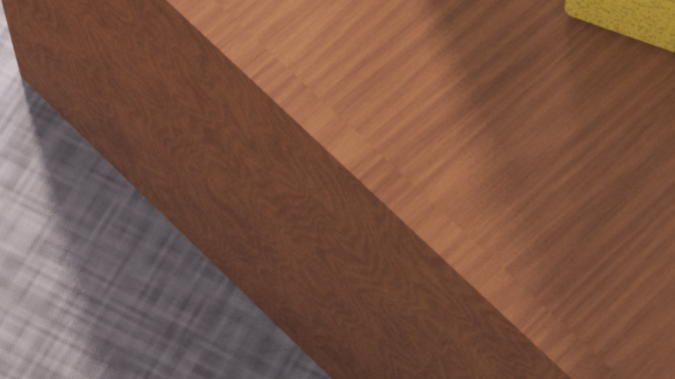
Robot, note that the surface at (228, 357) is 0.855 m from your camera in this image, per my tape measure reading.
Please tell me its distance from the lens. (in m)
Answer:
0.855 m.
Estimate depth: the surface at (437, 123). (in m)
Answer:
0.699 m.
